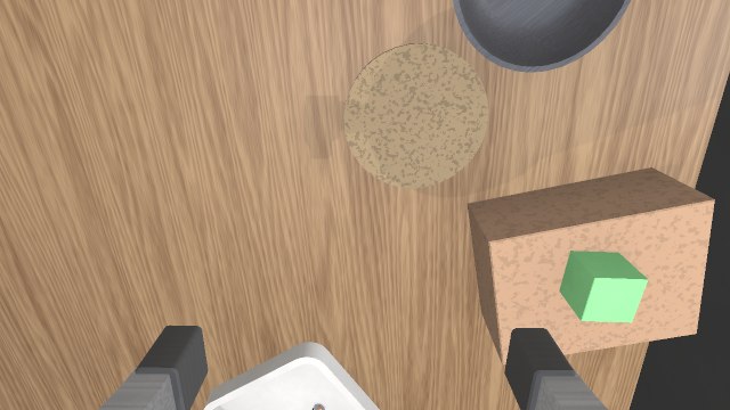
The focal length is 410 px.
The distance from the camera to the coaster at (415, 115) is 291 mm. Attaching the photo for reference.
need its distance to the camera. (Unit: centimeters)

29.1 centimeters

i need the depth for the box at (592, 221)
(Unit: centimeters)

approximately 26.2 centimeters

